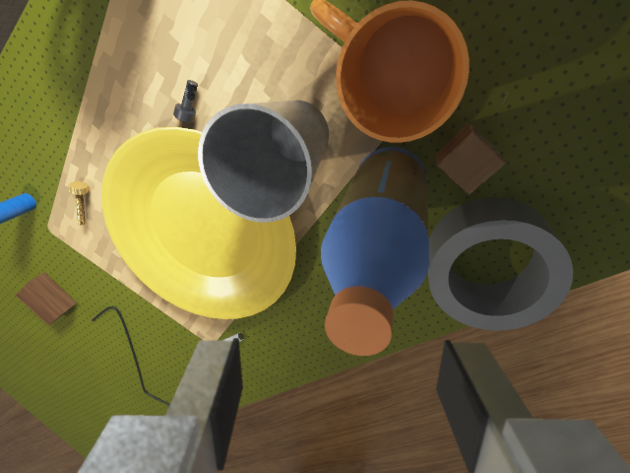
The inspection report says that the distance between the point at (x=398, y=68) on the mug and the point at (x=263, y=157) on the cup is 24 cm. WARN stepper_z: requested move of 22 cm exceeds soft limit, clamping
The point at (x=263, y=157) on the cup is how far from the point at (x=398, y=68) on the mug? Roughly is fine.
24 cm

